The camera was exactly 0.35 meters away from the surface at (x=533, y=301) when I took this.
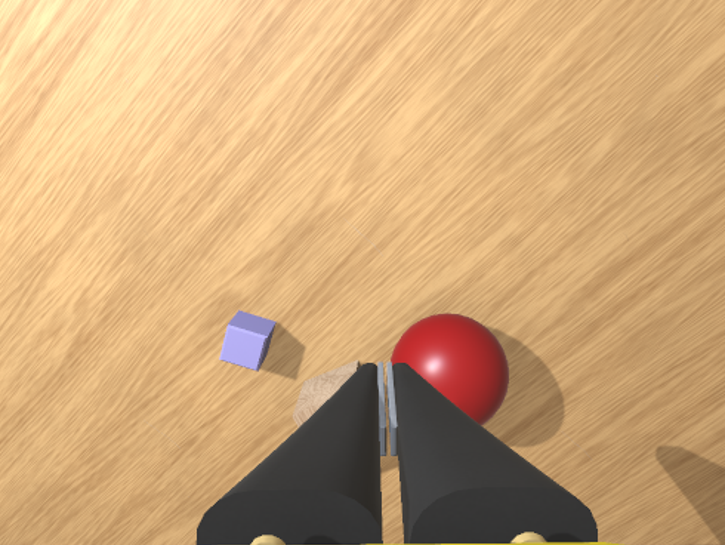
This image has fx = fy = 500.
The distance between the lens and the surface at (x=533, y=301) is 0.35 meters.
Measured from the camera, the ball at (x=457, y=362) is 0.291 meters away.
